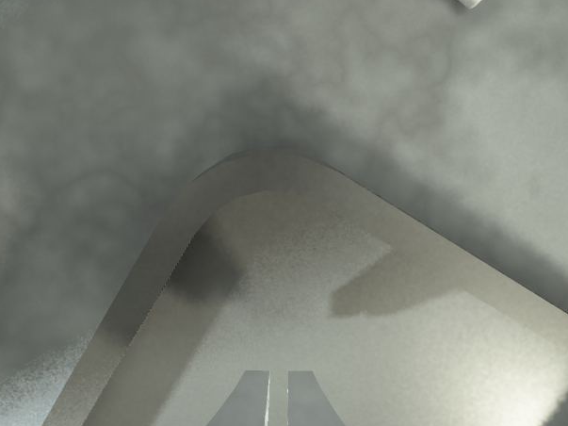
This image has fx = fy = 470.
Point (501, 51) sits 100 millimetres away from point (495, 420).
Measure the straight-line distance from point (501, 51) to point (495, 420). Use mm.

100 millimetres

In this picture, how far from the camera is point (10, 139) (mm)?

115 millimetres

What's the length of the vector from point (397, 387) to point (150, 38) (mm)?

110 millimetres

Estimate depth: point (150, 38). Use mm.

112 millimetres

